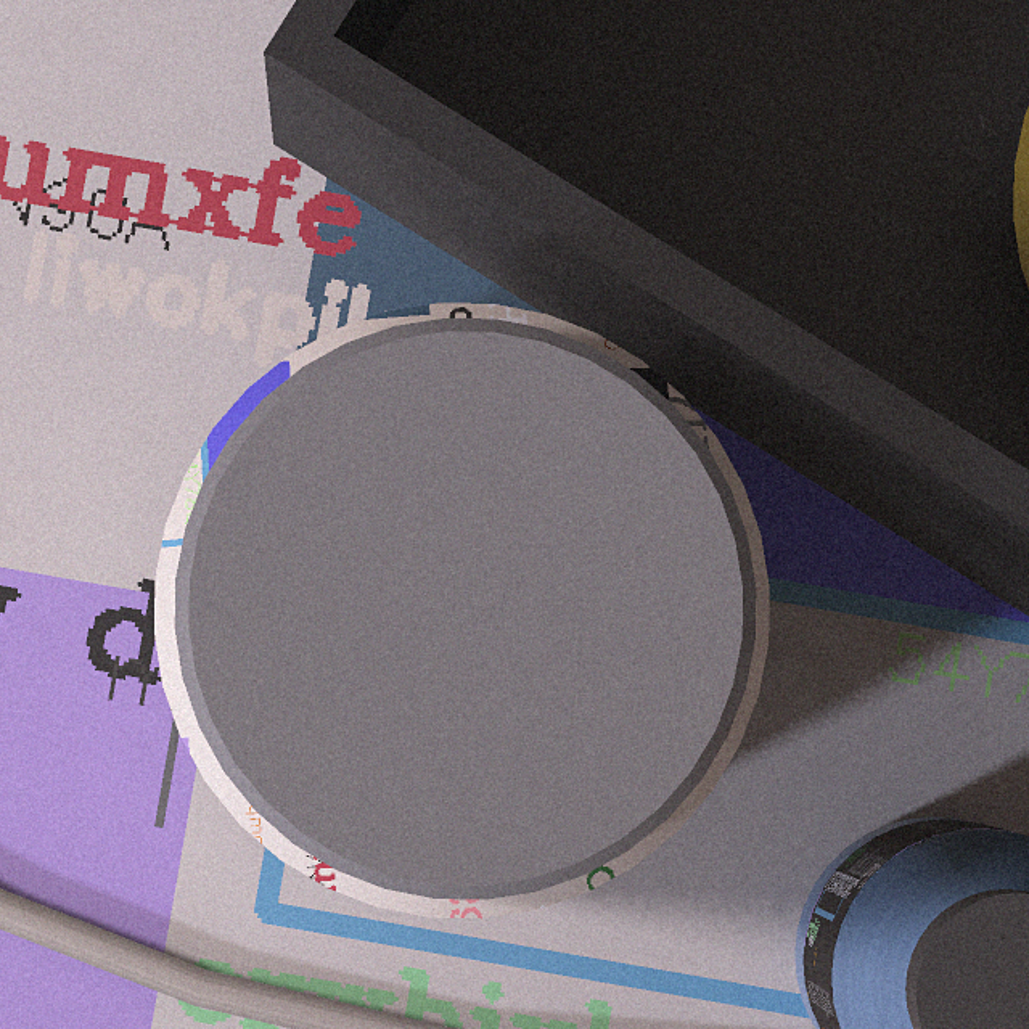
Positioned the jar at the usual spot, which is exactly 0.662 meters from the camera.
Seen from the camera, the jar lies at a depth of 0.662 meters.
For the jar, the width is 0.087 meters.
